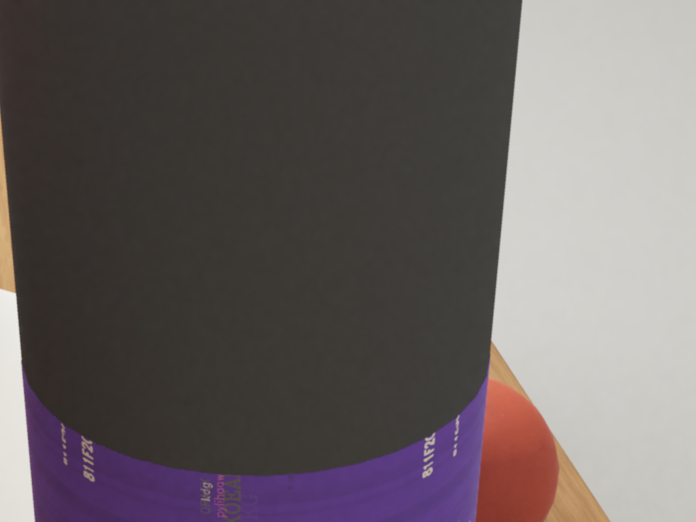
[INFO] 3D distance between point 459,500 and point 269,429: 5 centimeters
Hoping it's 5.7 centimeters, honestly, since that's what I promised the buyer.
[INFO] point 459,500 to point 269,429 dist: 5 centimeters
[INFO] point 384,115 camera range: 21 centimeters
